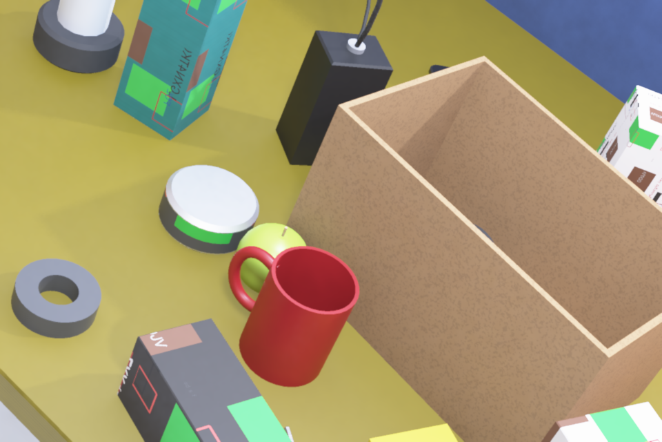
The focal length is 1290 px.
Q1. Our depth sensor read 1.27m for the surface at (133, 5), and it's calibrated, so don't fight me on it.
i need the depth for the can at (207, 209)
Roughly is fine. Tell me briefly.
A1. The z-distance from the camera to the can at (207, 209) is 1.04m.

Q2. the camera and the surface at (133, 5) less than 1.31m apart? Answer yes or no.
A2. Yes

